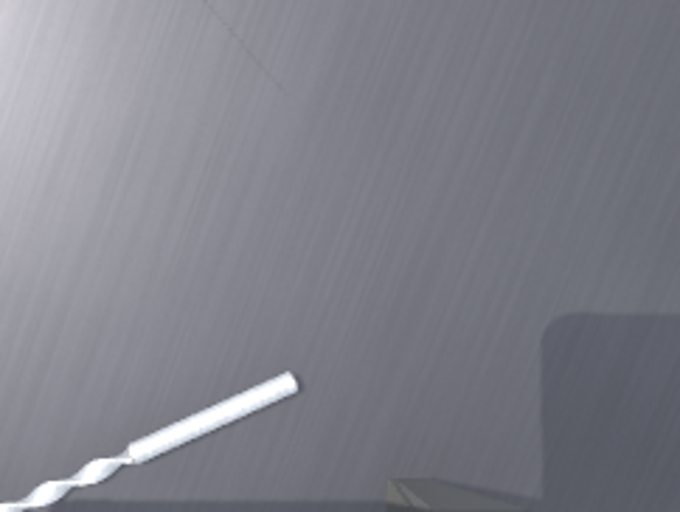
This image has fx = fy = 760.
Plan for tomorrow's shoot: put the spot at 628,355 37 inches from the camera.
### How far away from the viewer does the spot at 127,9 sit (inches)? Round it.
Around 4 inches.

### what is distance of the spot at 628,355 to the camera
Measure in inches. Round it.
Around 5 inches.

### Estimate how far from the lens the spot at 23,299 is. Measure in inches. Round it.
Around 4 inches.

